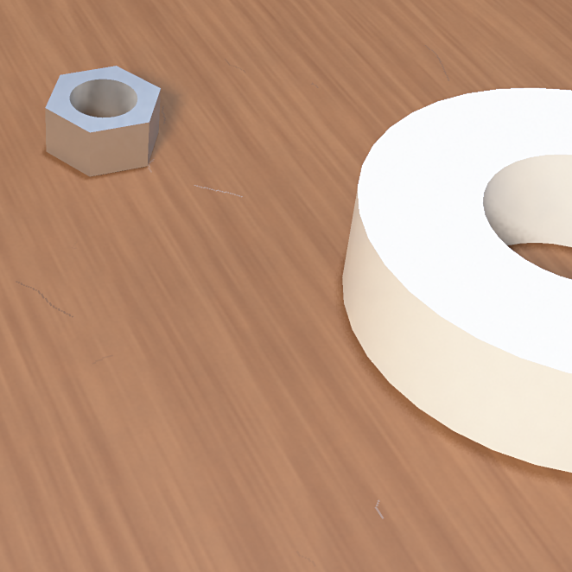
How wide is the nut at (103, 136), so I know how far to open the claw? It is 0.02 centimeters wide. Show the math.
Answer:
0.02 centimeters can't be right, so I'll go by the picture.
Depth: about 23.9 cm
Opposite edges: (46, 122), (158, 120)
Size in the image = sqrt((158 - 46)^2 + (122 - 120)^2) = 112 px
Focal length: about 1310 px
True size = depth * size in the image / focal length = 23.9 * 112 / 1310 = 2.0 cm
